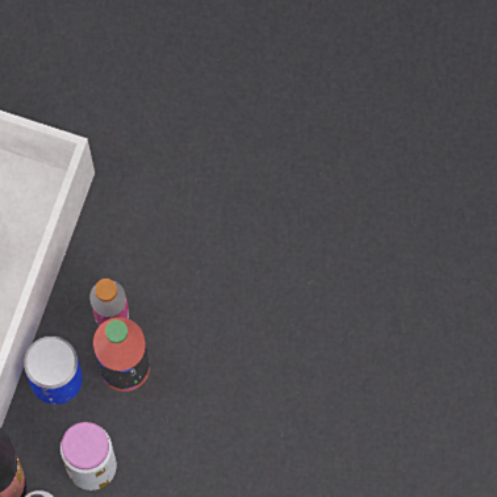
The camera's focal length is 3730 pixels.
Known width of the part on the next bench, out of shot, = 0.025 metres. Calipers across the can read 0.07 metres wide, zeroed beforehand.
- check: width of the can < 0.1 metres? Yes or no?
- yes
